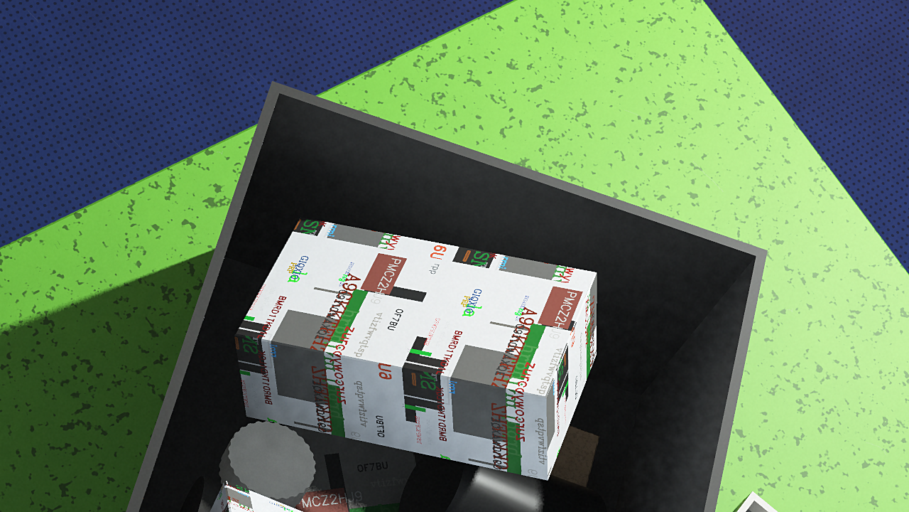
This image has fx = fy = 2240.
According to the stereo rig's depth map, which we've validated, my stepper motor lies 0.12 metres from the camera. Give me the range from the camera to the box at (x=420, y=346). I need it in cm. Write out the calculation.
Real span ≈ 11.9 cm
Opposite edges: (393, 447), (437, 242)
Span in the image = √((437 − 393)² + (447 − 242)²) = 210 px
Distance = focal length × real span ÷ span in the image = 2240 × 11.9 ÷ 210 = 126.9 cm
